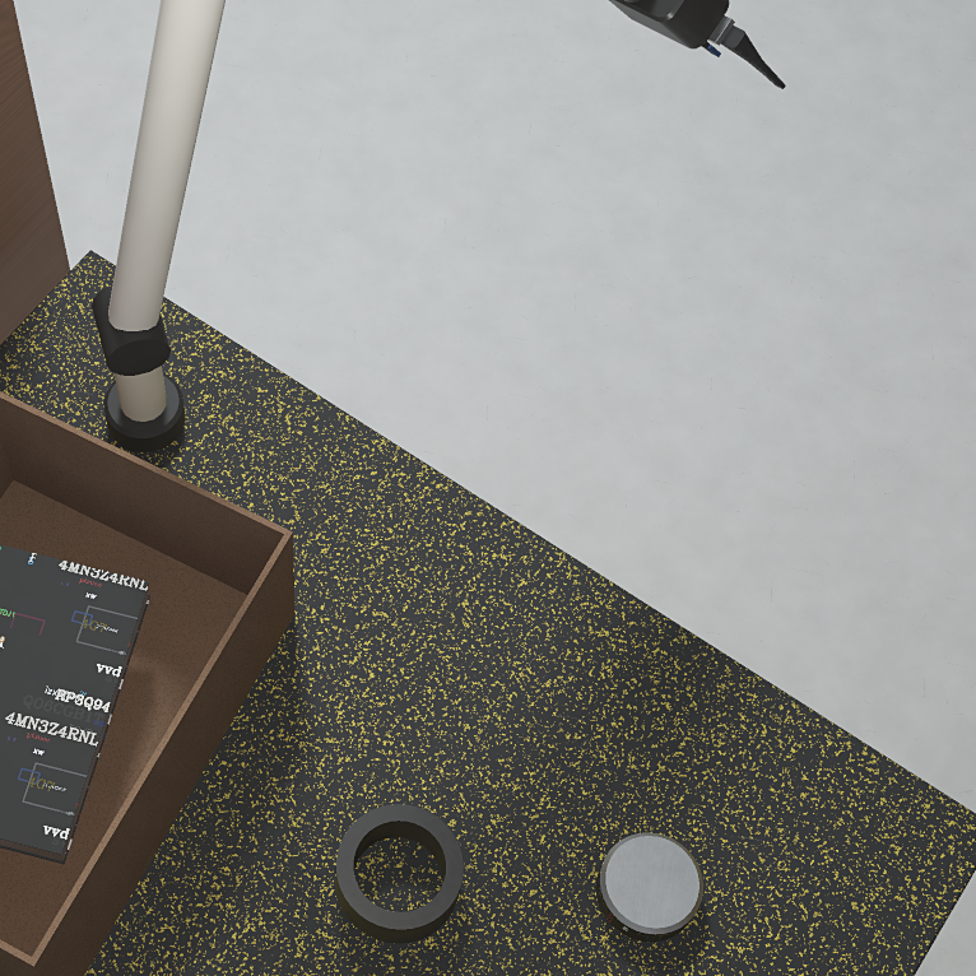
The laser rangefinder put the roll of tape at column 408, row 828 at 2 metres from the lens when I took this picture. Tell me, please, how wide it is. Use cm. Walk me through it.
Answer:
Depth = 200.0 cm (from the question)
Opposite edges: (337, 858), (459, 889)
Span in the image = sqrt((459 - 337)^2 + (889 - 858)^2) = 126 px
Focal length: about 1870 px
Real span = depth * span in the image / focal length = 200.0 * 126 / 1870 = 13.5 cm
